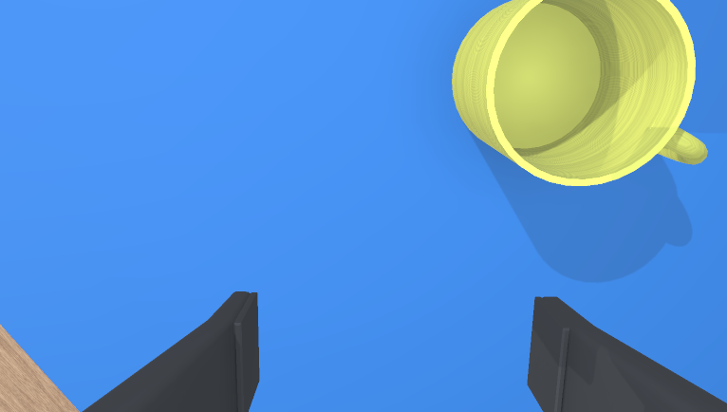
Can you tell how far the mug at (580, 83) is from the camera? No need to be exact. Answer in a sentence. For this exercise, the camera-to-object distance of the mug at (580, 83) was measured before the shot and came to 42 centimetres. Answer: The depth is 42 centimetres.
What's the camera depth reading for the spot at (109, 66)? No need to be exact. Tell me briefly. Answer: 42 centimetres.
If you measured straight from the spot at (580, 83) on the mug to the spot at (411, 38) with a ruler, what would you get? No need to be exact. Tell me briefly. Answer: 13 centimetres
